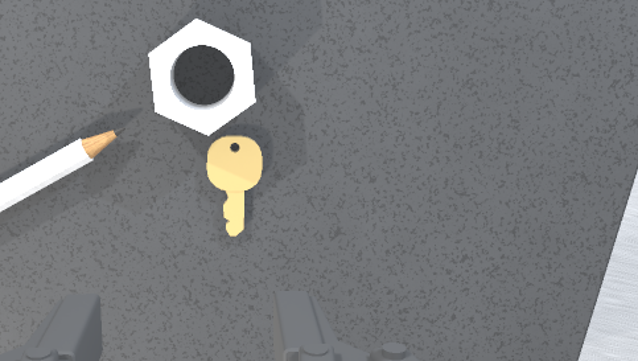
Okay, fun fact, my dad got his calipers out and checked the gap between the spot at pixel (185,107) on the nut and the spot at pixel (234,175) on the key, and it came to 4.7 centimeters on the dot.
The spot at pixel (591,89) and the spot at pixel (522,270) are 9.7 centimeters apart.
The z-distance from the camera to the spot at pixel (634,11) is 37.5 centimeters.
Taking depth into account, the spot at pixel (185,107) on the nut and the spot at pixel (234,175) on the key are 4.7 centimeters apart.
